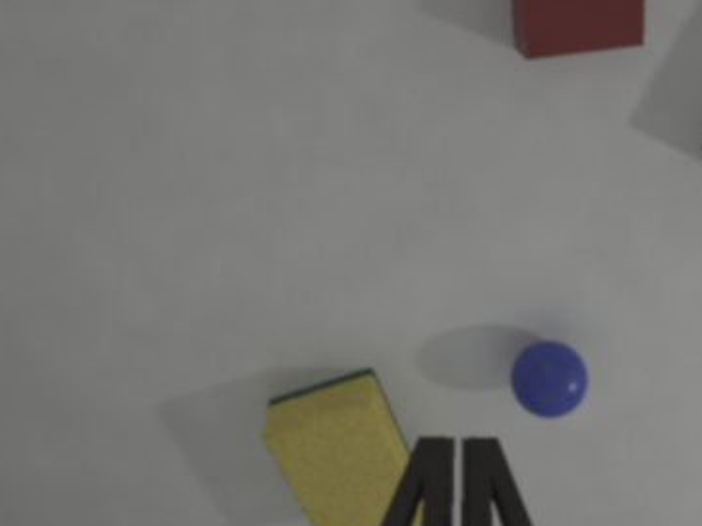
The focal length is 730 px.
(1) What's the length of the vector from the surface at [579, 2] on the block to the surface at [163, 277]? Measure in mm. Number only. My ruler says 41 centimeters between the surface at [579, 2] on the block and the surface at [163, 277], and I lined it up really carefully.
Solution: 410
